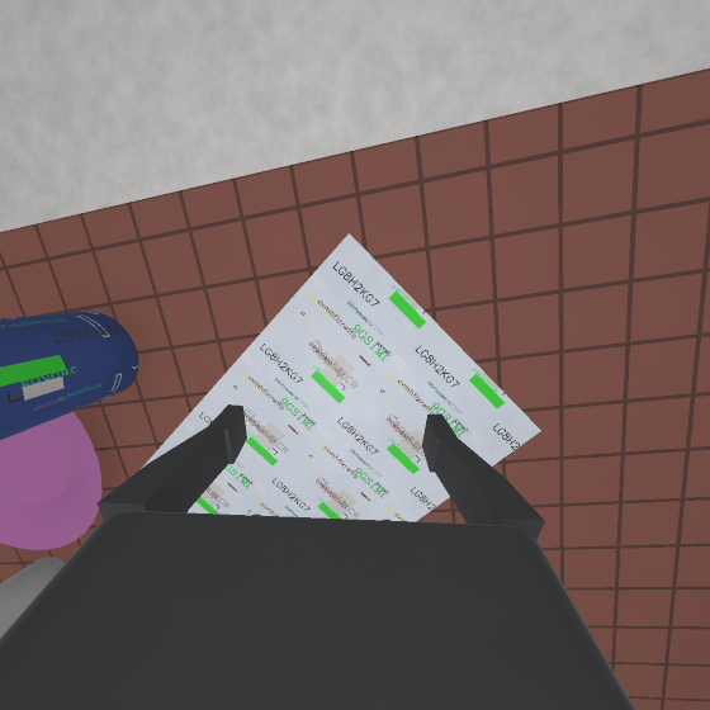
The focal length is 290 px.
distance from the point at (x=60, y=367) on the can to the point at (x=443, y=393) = 10.4 inches.
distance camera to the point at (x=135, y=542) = 2.6 inches.
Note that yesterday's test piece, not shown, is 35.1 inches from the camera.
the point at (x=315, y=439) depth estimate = 9.9 inches.
